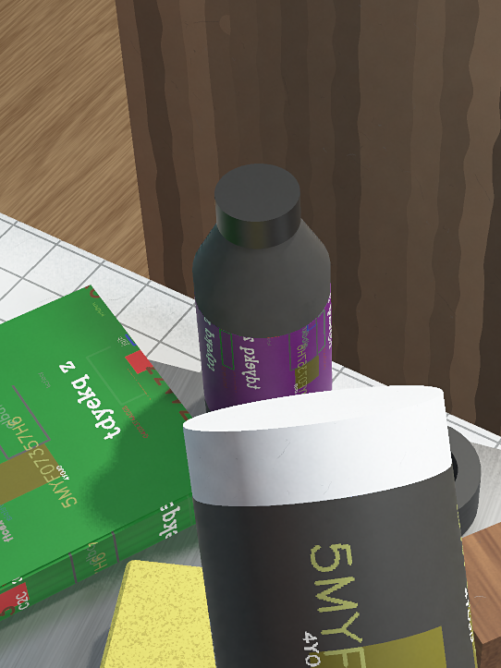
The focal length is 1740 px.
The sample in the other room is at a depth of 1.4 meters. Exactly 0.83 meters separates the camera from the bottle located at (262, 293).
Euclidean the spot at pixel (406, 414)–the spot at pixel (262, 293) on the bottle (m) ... 0.375
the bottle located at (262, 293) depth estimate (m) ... 0.83
